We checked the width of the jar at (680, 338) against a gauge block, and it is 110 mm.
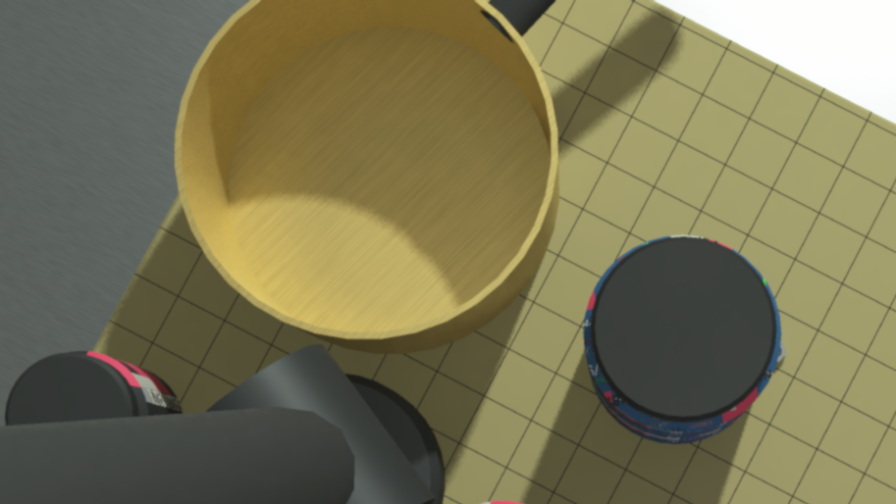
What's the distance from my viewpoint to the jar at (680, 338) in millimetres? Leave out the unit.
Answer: 1002
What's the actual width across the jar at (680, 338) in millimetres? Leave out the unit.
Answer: 110
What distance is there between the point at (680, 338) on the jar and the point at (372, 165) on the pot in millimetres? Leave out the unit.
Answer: 267
